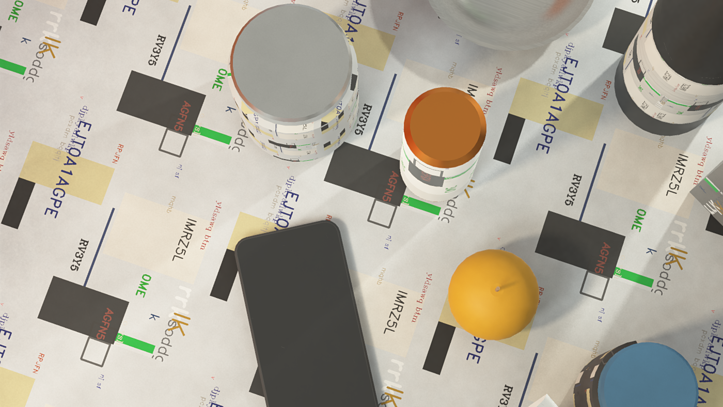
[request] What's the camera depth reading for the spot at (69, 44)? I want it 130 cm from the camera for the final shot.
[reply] 111.5 cm
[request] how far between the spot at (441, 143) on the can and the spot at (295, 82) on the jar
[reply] 10.4 cm
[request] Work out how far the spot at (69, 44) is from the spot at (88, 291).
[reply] 18.3 cm
